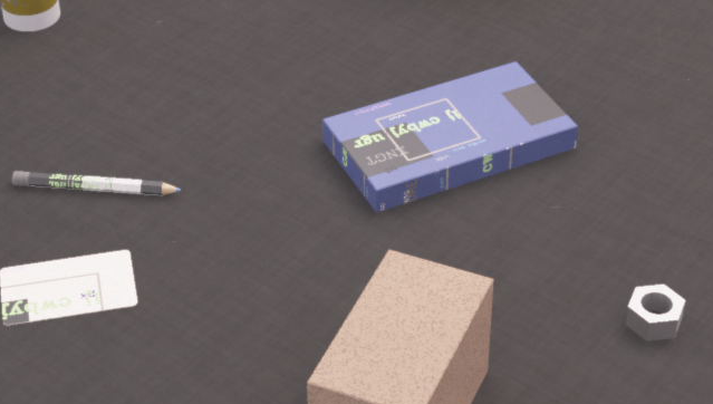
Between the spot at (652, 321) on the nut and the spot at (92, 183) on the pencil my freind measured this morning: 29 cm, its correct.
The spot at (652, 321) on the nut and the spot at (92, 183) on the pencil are 29 cm apart.
